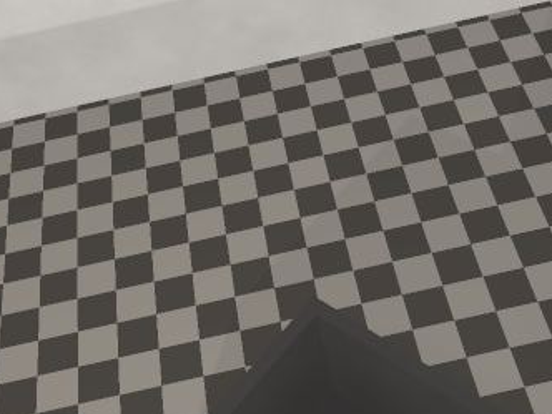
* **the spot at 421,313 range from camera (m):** 0.313
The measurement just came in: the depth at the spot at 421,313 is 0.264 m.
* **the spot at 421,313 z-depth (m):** 0.264
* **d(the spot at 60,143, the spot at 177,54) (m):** 0.213
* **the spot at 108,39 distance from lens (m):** 0.524
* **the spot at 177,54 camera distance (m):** 0.541
